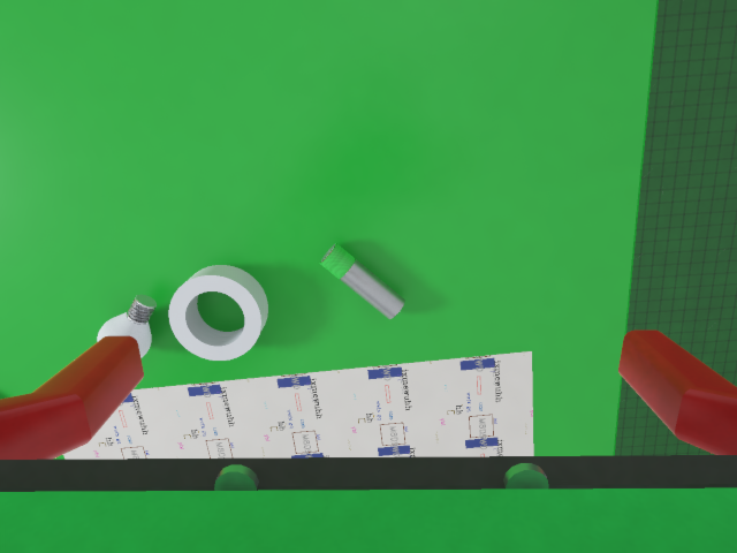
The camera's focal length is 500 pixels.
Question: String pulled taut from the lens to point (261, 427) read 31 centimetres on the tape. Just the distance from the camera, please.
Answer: 31 centimetres.

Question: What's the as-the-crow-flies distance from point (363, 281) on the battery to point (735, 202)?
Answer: Approximately 92.8 centimetres.

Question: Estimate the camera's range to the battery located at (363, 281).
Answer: Approximately 26.6 centimetres.

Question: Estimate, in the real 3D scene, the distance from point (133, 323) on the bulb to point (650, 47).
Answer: Approximately 29.5 centimetres.

